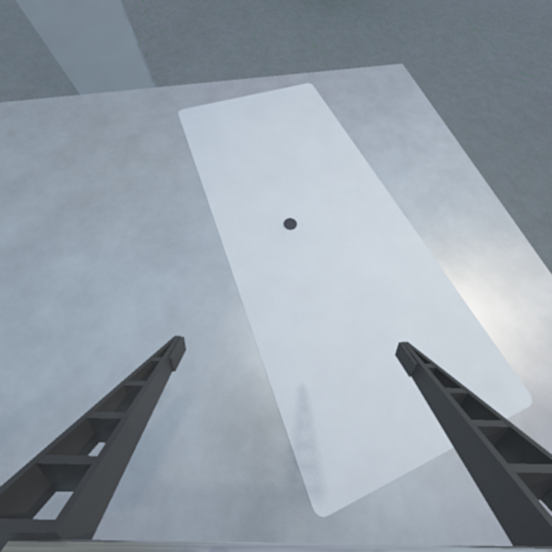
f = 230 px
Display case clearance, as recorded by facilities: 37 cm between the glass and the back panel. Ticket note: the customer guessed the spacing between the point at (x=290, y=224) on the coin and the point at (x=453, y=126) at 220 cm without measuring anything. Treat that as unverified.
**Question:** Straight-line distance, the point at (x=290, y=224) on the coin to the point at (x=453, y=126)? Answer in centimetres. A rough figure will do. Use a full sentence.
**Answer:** A string stretched from the point at (x=290, y=224) on the coin to the point at (x=453, y=126) would measure 169 cm.

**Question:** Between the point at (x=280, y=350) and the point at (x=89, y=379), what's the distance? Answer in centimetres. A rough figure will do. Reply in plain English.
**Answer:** Straight-line distance, the point at (x=280, y=350) to the point at (x=89, y=379): 20 cm.

